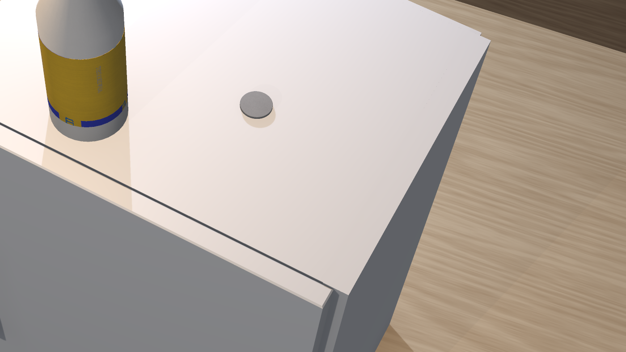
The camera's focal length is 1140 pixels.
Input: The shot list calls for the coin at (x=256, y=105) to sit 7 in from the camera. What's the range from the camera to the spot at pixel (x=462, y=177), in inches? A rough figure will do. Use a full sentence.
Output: Along the camera's viewing axis, the spot at pixel (x=462, y=177) is 49 in out.
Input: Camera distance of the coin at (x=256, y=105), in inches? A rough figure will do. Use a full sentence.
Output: The coin at (x=256, y=105) is at a depth of 28 in.
